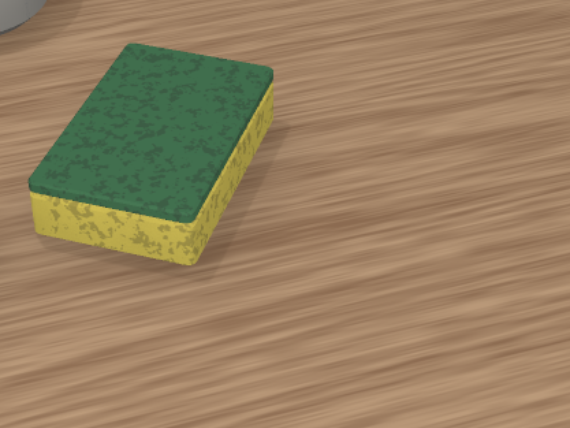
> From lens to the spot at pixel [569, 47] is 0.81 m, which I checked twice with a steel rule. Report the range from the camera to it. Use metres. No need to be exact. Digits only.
0.81
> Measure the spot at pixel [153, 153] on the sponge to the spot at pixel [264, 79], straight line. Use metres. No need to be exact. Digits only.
0.08
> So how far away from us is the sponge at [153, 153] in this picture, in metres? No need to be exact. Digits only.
0.67
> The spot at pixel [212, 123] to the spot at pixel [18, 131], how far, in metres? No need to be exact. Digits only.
0.12
